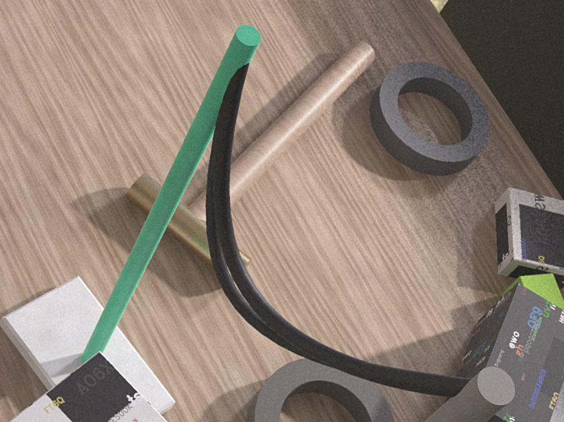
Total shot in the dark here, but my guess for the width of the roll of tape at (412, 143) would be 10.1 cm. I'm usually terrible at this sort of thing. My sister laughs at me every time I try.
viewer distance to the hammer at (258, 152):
105 cm.
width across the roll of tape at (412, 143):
10.9 cm.
